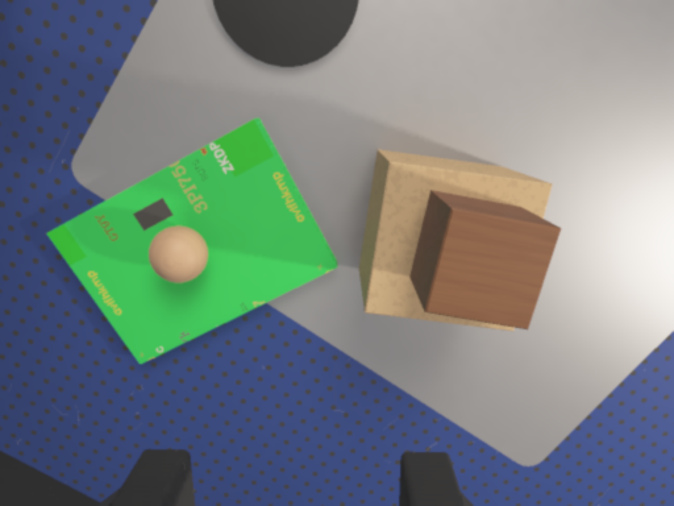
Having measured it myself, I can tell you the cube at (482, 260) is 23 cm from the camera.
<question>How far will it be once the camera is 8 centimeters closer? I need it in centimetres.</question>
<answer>That would be 15 centimeters.</answer>
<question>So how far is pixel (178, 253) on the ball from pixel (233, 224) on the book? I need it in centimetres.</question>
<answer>It comes to 5 centimeters.</answer>
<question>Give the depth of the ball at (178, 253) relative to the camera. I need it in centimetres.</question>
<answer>The camera is 32.2 centimeters from the ball at (178, 253).</answer>
